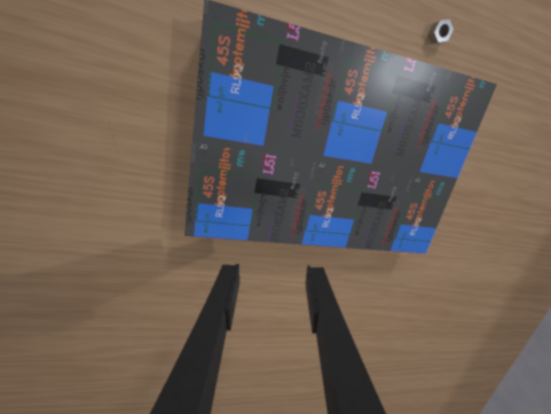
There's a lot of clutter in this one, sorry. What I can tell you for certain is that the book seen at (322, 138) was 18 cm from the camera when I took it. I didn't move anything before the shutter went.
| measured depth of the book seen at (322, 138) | 18 cm |
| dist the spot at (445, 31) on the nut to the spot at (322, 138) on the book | 13 cm |
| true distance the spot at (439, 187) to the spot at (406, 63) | 10.4 cm |
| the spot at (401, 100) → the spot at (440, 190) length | 8.7 cm |
